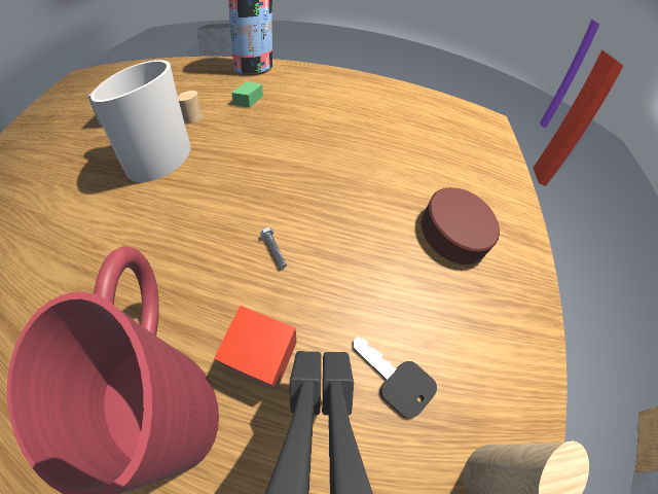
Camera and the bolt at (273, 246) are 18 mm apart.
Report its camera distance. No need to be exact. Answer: Roughly 18 cm. The 18 mm figure must have the wrong number or unit.
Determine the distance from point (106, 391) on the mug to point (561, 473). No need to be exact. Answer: 23 cm
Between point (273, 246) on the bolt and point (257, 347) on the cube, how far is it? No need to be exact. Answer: 7 cm
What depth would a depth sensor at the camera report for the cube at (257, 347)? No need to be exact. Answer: 12 cm
